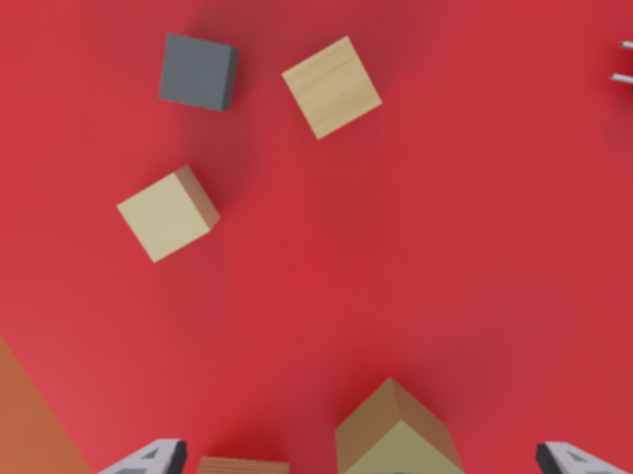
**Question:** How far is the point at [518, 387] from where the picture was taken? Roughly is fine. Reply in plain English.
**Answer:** It's 29 cm away.

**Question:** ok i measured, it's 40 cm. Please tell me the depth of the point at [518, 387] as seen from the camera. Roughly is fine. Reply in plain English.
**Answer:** It's 40 cm, as stated.

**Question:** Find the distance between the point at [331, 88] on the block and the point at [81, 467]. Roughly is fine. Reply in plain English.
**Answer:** I get 31 cm.

